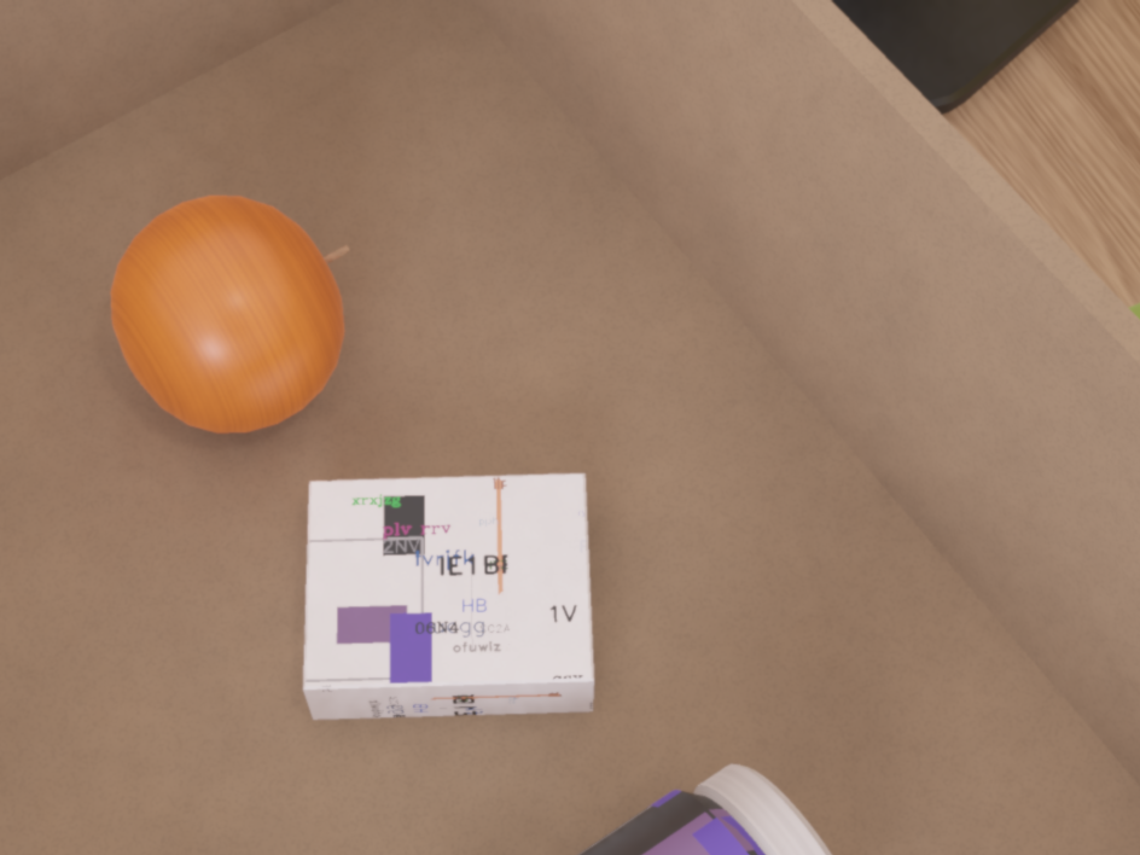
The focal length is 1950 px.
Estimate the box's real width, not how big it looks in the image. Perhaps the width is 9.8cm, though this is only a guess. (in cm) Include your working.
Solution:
Depth ≈ 60.4 cm
Endpoints: (305, 600), (589, 592)
Apparent span = √((589 − 305)² + (600 − 592)²) = 284 px
Physical span = depth × apparent span / focal length = 60.4 × 284 / 1950 = 8.8 cm
